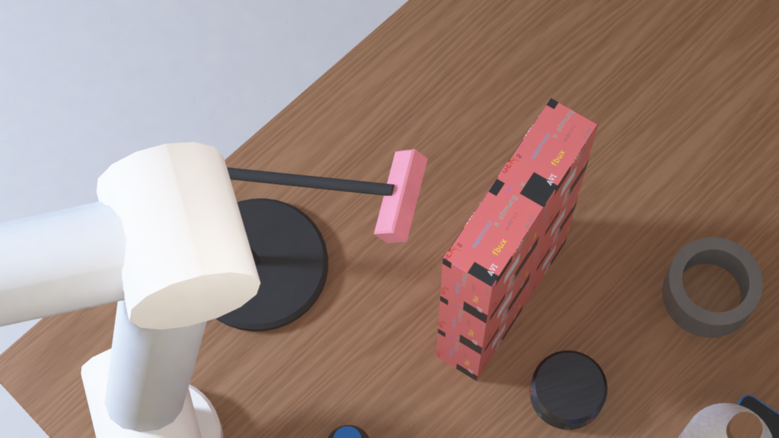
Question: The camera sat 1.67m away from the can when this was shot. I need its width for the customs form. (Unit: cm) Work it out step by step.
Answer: Depth = 167.0 cm (your figure)
Edge pixels: (533, 372), (602, 407)
Apparent size = √((602 - 533)² + (407 - 372)²) = 77 px
Focal length ≈ 1500 px
Real size = depth · apparent size / focal length = 167.0 · 77 / 1500 = 8.6 cm
